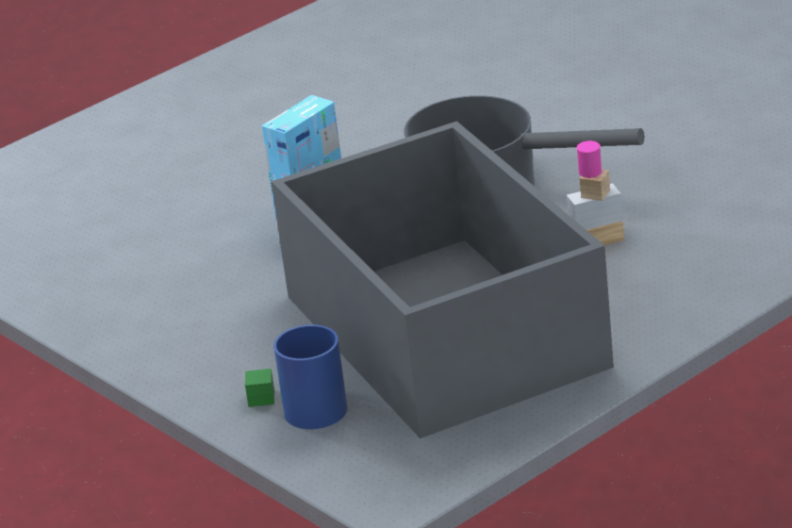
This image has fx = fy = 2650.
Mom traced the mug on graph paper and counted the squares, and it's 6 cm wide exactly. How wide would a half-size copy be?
3 cm
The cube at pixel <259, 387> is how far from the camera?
253 cm
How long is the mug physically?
10 cm
